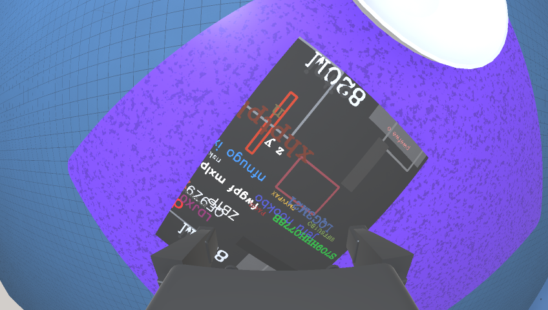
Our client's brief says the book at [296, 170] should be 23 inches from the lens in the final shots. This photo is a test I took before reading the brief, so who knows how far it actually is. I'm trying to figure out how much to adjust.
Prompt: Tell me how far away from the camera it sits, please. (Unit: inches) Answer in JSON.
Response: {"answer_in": 6.2}

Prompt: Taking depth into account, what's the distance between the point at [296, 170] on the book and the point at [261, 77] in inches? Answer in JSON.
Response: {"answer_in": 2.8}

